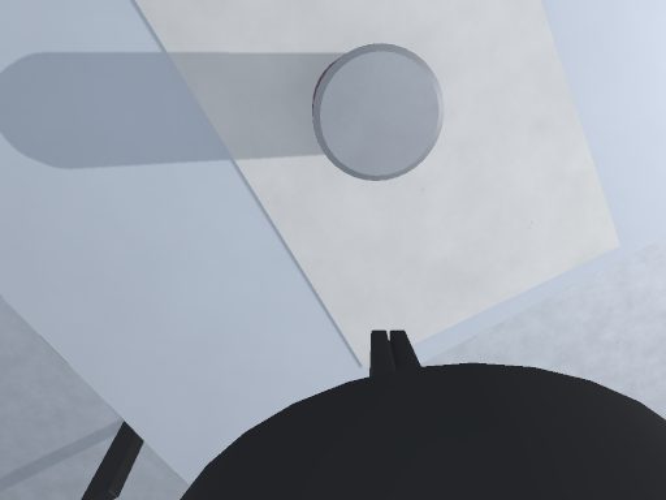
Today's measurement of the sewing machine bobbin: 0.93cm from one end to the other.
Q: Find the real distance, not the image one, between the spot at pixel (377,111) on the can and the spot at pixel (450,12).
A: About 14.3cm apart.
